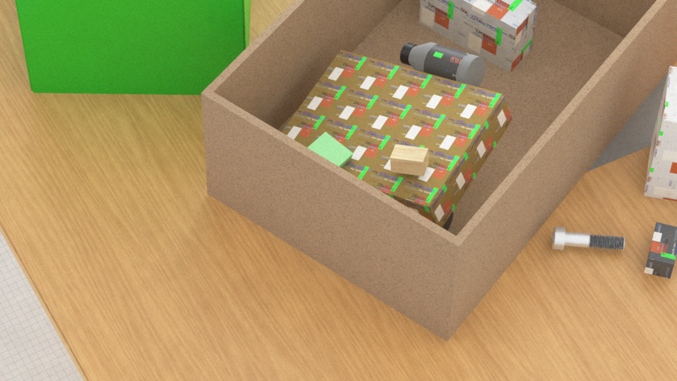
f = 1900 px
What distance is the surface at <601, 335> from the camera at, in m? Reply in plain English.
2.5 m.
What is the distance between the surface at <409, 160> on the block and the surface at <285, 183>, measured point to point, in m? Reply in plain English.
Estimated: 0.17 m.
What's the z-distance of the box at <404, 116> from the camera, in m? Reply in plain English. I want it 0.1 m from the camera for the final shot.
2.53 m, roughly.
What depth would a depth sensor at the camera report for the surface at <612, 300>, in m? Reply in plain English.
Roughly 2.53 m from the viewpoint.
